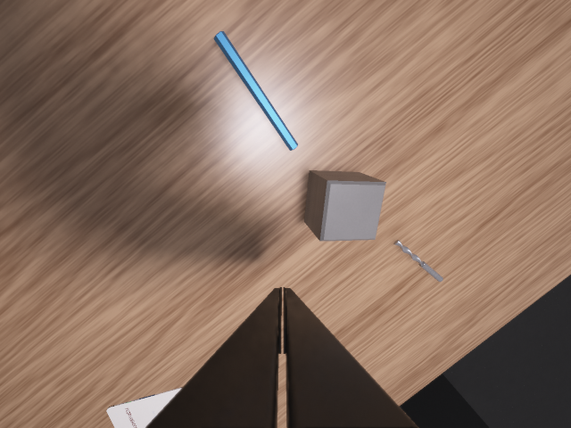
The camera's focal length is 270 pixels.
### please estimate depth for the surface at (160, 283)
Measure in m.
0.16 m

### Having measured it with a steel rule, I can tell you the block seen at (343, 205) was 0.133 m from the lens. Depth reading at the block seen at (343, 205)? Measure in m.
0.133 m

